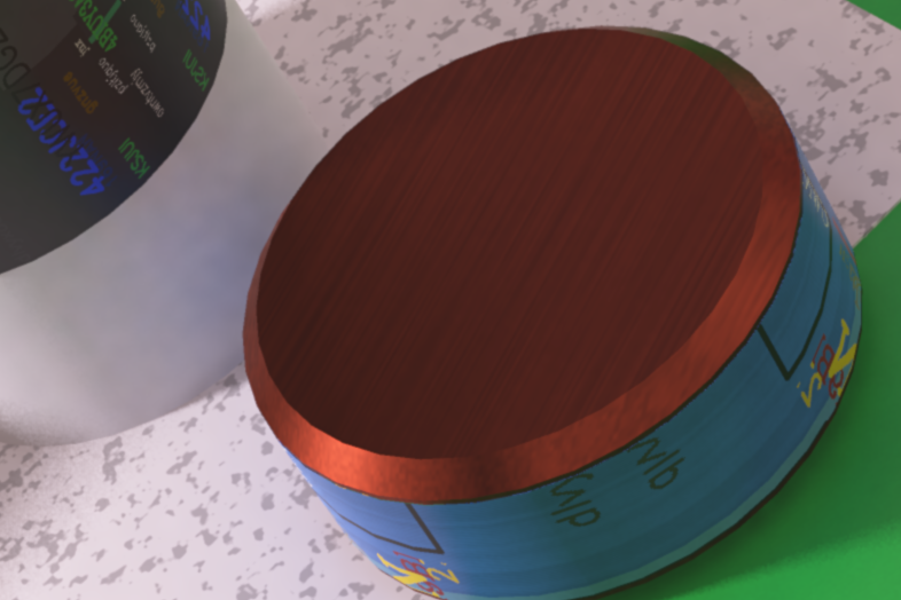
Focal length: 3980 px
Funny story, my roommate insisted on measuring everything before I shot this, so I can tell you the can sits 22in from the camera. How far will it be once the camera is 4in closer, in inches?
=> 18in.
